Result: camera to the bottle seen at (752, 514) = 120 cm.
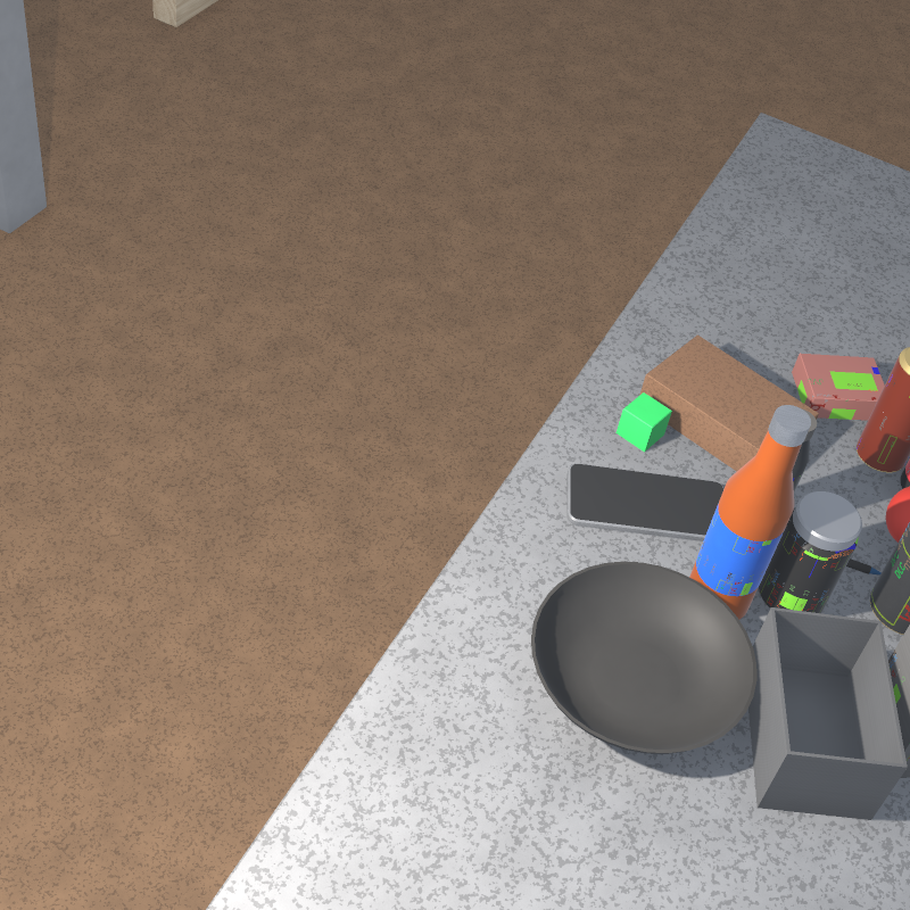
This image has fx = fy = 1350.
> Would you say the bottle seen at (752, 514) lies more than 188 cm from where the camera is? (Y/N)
N
